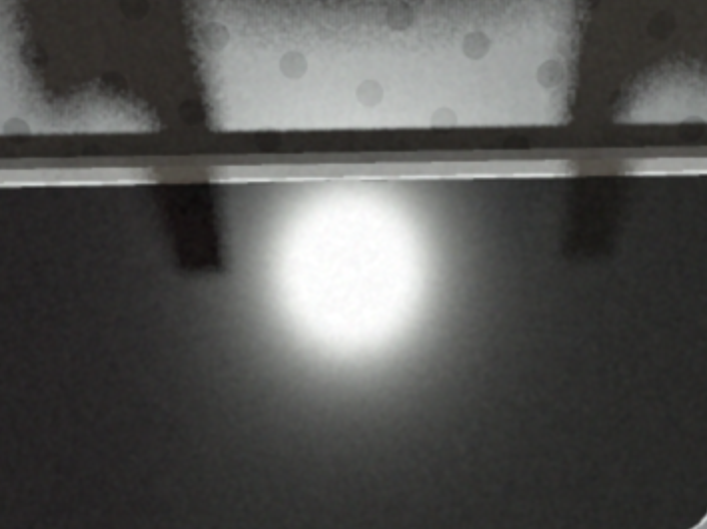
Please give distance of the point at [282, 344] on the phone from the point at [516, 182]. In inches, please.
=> roughly 1.7 in
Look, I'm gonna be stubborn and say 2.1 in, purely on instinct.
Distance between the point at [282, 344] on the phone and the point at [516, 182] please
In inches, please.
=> roughly 1.7 in
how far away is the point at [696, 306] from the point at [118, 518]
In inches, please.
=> roughly 4 in
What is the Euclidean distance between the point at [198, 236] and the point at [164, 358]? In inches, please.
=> roughly 0.9 in
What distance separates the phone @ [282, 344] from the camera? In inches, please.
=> roughly 5.8 in
